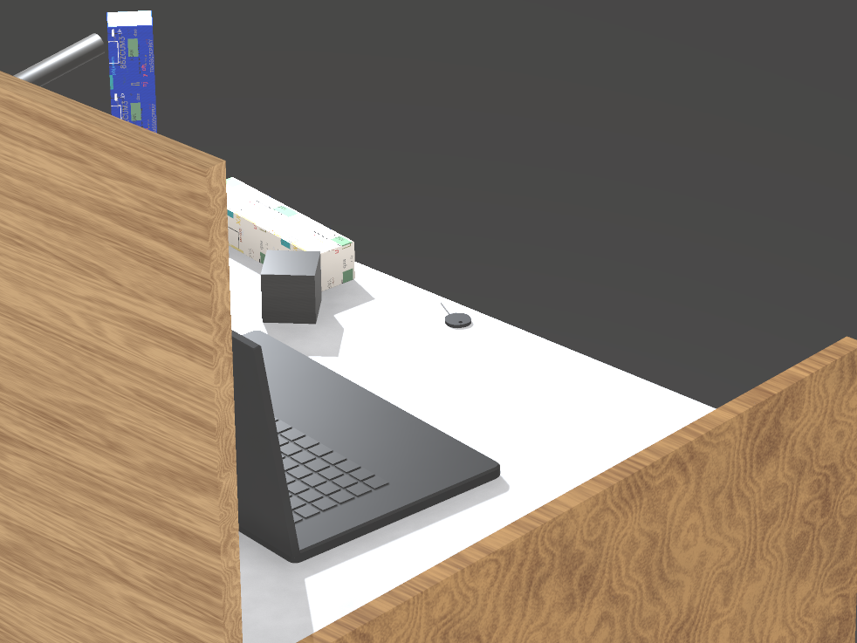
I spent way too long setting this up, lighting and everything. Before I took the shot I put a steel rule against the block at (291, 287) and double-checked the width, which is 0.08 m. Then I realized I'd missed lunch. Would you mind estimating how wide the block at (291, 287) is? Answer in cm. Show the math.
Physical size = 8.0 cm (given)
No estimate is needed, so the answer is 8.0 cm.
